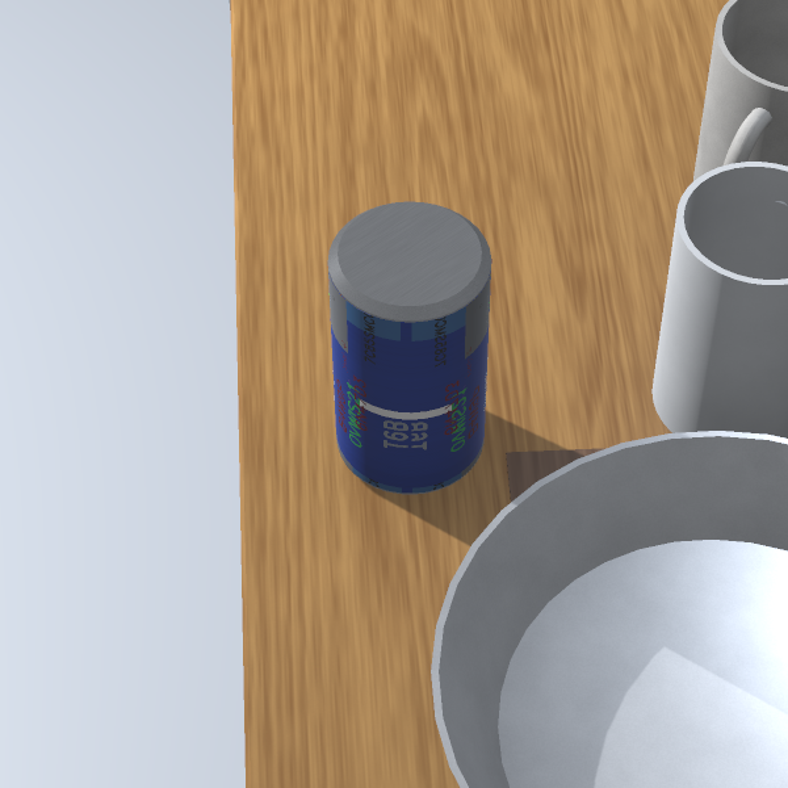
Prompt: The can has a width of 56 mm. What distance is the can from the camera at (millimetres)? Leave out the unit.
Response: 707

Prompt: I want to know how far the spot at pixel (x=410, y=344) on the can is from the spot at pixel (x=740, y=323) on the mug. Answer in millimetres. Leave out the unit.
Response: 121

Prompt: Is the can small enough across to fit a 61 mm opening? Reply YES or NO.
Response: YES.

